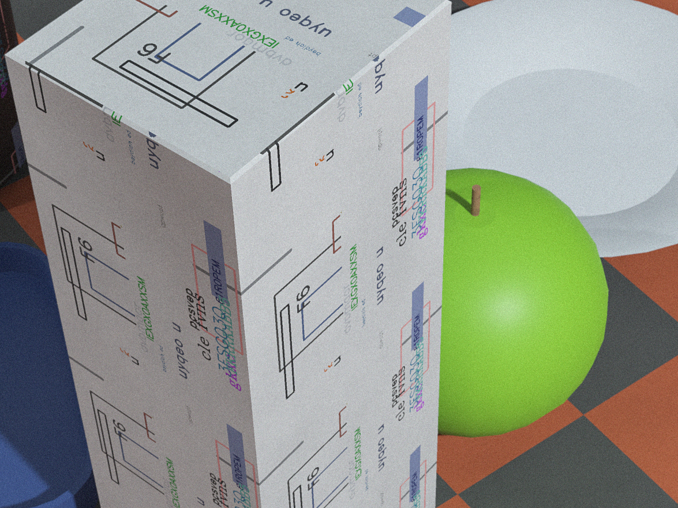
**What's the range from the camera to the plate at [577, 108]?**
It's roughly 24.5 inches from the lens.

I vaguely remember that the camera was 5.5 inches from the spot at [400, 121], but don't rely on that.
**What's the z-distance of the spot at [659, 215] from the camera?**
Depth: 22.6 inches.

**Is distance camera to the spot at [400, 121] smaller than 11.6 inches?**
no

